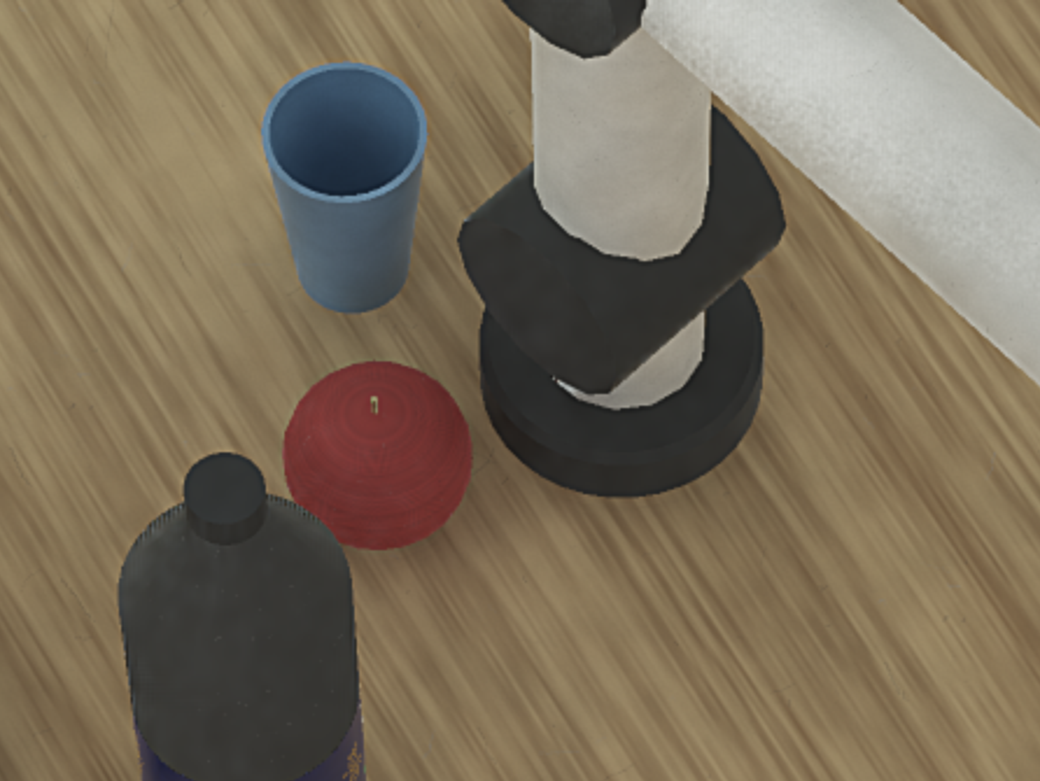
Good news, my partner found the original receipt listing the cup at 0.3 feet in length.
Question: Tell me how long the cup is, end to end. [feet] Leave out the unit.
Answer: 0.3

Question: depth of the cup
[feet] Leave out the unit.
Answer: 8

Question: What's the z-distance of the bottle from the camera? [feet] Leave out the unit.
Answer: 7.1

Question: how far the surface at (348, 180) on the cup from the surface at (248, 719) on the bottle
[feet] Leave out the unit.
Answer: 1.1

